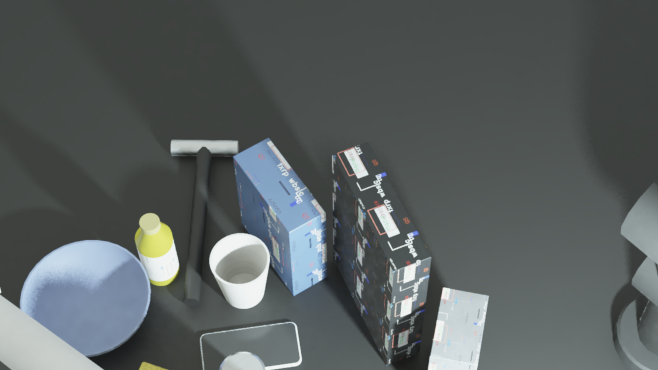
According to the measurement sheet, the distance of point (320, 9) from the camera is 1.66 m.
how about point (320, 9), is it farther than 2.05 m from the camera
no
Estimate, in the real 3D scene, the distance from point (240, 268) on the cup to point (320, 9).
0.41 m
